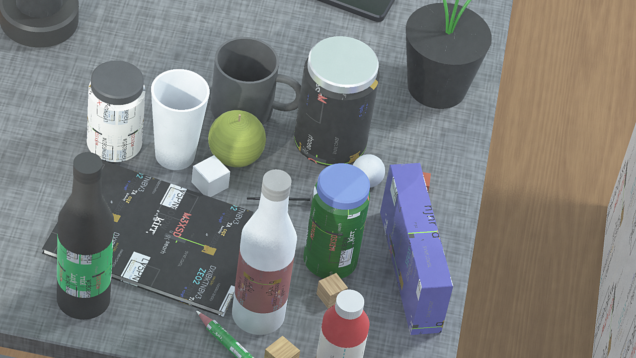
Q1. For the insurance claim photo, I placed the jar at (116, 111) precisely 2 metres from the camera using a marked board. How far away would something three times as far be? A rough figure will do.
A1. 6 metres

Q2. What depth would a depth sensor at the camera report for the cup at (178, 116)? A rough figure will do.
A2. 2 metres

